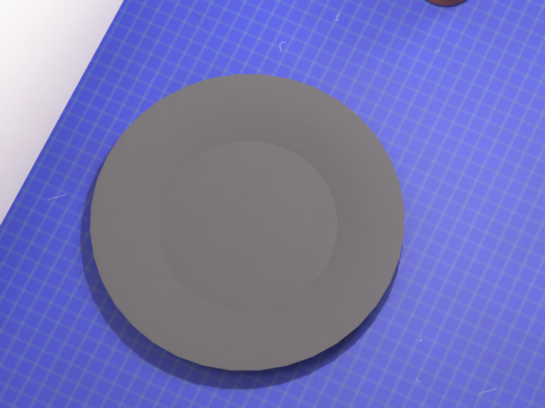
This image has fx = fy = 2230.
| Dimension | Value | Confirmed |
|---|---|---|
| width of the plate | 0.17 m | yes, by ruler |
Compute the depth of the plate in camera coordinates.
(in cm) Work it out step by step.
True size = 17.0 cm, as given
Opposite edges: (90, 222), (403, 222)
Apparent size = 403 - 90 = 313 px
Distance from the camera = focal length * true size / apparent size = 2230 * 17.0 / 313 = 121.1 cm
